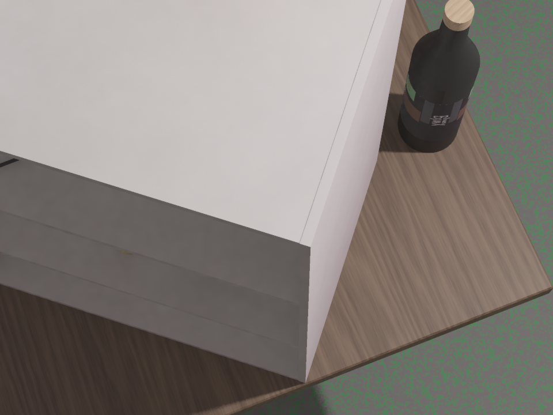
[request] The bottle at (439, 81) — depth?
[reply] 1.262 metres
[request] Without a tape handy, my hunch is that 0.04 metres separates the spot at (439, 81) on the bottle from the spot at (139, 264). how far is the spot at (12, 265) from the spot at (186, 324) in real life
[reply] 0.225 metres
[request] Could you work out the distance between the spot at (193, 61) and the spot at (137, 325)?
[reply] 0.563 metres
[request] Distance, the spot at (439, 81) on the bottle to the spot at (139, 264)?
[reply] 0.38 metres
